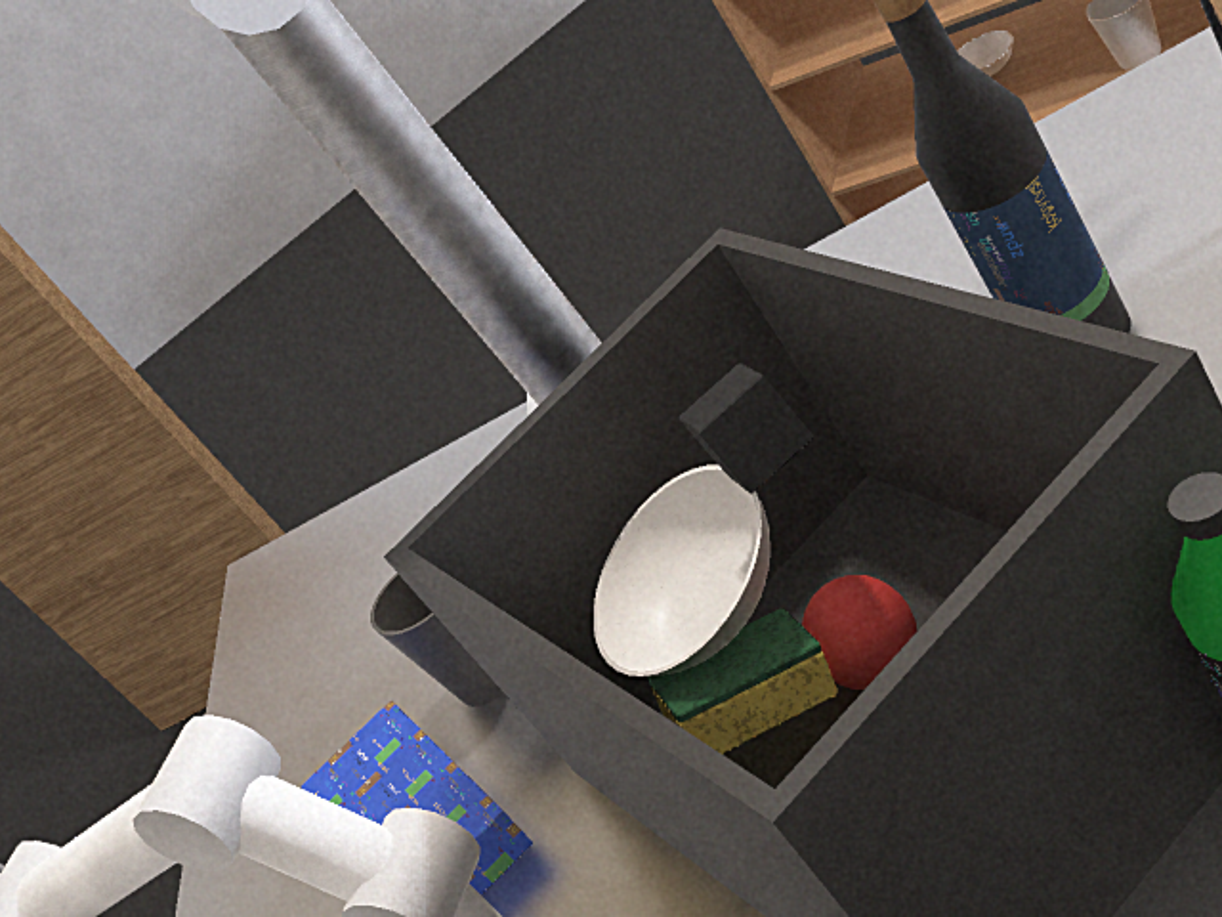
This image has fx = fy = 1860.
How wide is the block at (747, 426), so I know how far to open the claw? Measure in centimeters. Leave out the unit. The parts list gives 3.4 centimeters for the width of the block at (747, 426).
3.4
